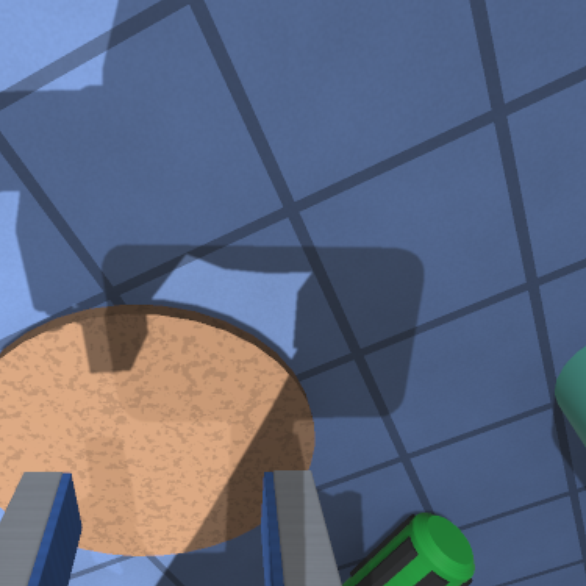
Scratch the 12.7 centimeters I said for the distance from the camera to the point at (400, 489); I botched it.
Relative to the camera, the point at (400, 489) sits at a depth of 17.6 centimeters.
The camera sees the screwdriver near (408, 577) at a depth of 16.9 centimeters.
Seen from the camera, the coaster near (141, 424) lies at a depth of 14 centimeters.
